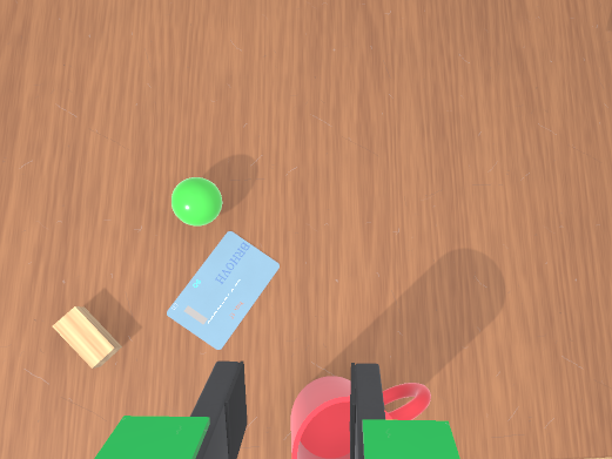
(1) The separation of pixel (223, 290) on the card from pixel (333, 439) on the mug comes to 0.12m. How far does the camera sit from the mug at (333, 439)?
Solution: 0.29m.
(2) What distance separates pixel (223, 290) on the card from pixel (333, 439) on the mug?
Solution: 0.12m.
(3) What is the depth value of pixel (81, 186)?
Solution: 0.32m.
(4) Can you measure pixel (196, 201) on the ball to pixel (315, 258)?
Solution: 0.09m.
